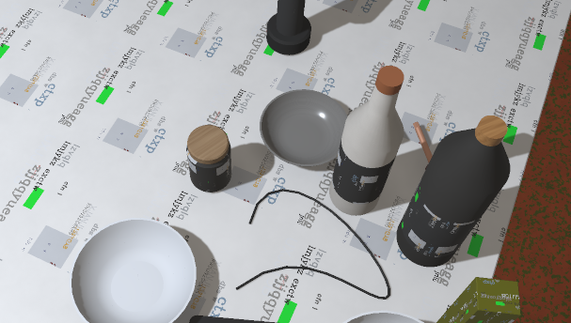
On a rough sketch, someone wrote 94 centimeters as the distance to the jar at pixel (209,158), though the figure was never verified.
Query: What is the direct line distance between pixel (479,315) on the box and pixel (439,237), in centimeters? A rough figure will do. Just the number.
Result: 15
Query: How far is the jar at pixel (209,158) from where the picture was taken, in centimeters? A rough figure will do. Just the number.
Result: 95
